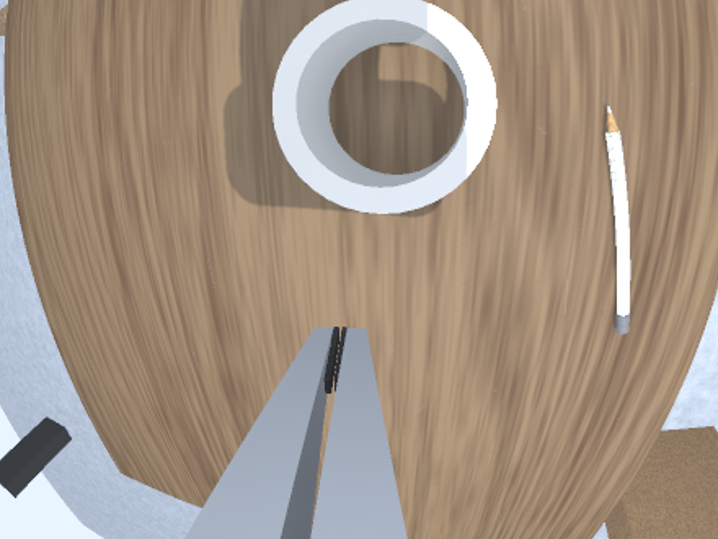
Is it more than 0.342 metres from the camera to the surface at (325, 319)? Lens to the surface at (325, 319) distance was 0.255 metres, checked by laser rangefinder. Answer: No
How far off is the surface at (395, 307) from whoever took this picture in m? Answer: 0.24 metres
